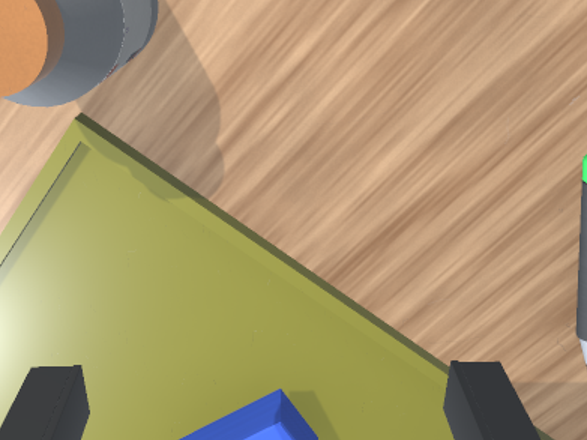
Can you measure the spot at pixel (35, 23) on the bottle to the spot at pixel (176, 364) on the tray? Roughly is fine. Approximately 19 cm.
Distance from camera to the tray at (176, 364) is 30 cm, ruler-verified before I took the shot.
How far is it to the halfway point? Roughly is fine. 15 cm.
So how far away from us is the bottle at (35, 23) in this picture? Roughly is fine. Approximately 15 cm.
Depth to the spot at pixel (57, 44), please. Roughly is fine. Approximately 16 cm.
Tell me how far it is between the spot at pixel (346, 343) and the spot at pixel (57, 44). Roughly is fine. Approximately 19 cm.
